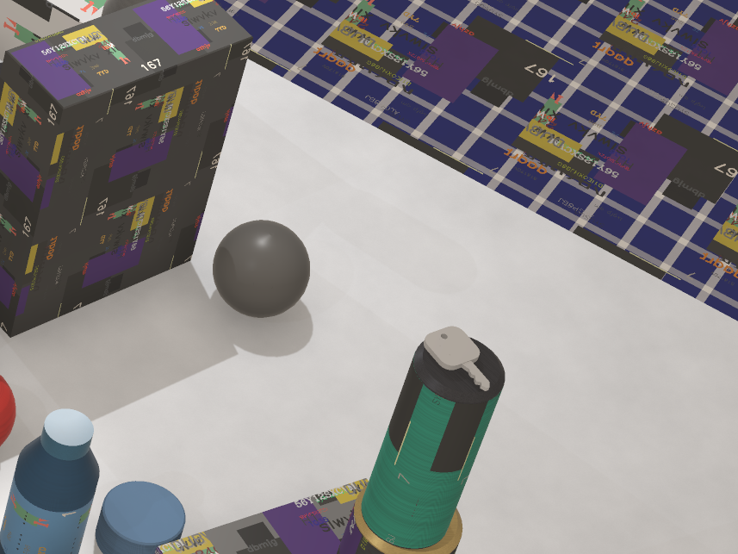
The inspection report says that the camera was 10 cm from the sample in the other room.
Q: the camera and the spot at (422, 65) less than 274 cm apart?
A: no
